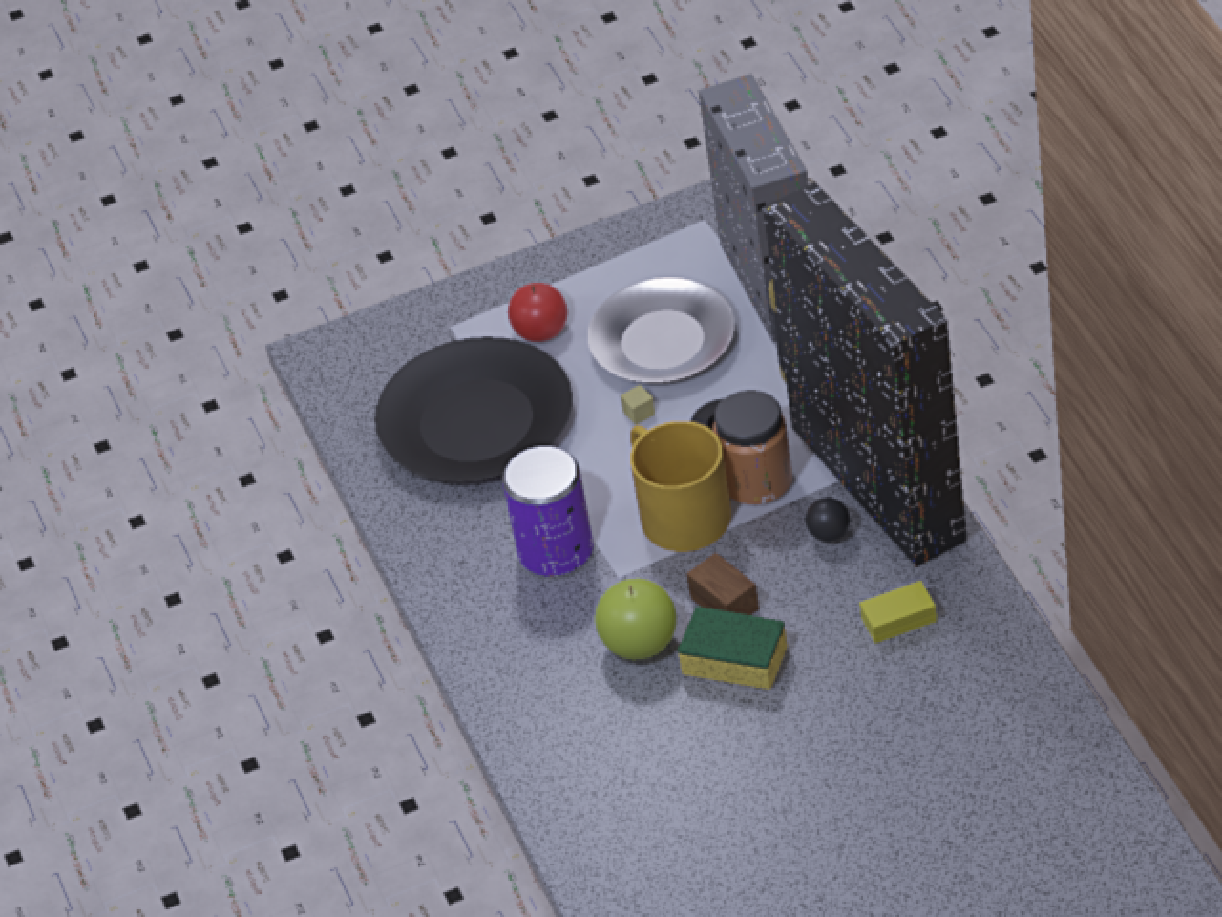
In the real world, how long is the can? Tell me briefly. Probably 0.12 metres.
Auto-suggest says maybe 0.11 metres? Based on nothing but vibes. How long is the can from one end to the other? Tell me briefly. Maybe 0.12 metres.
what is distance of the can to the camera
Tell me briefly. About 3.88 metres from the camera.
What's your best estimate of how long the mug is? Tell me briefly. About 0.12 metres, I think.
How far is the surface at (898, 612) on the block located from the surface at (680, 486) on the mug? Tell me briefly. roughly 0.24 metres
